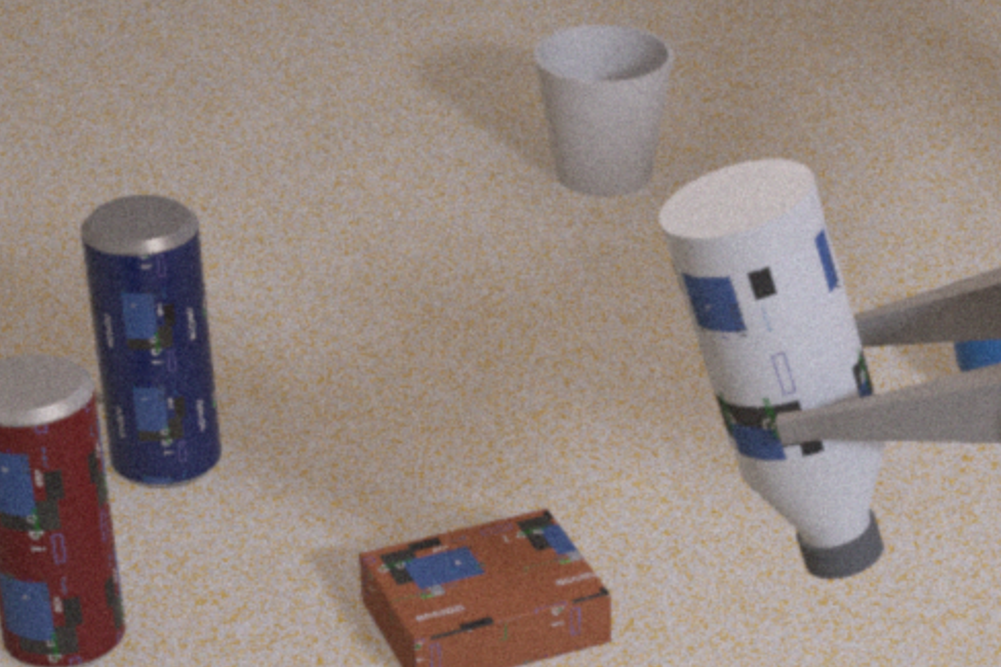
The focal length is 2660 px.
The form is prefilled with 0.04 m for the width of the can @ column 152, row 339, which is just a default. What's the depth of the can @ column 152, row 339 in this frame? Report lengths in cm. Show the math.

Real size ~ 5.1 cm
Edges: (97, 348), (209, 334)
Size in the image = sqrt((209 - 97)**2 + (348 - 334)**2) = 113 px
Distance = focal length * real size / size in the image = 2660 * 5.1 / 113 = 120.1 cm
